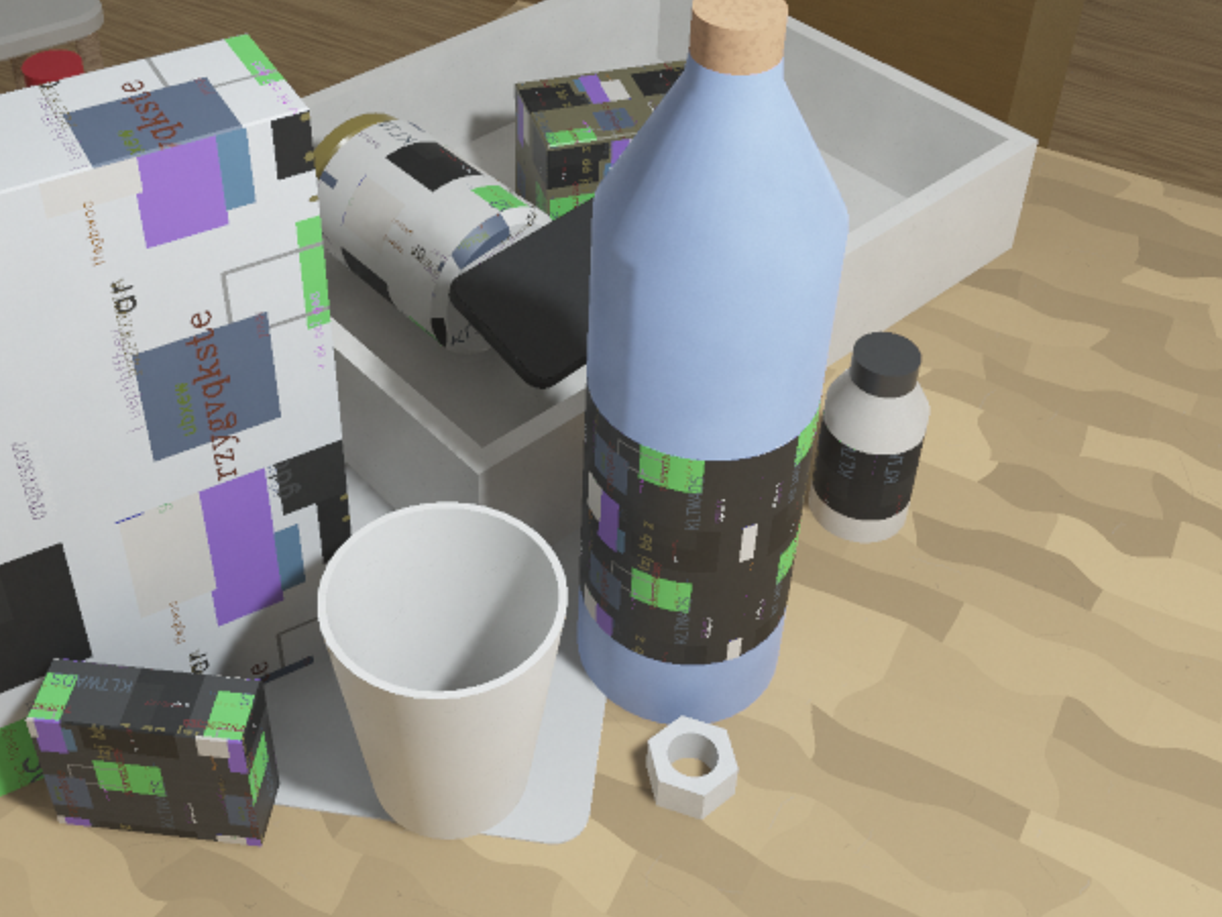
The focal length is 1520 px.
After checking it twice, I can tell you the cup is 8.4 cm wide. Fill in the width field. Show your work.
Actual size: about 8.4 cm, as given
There's nothing to calculate: the width is 8.4 cm.
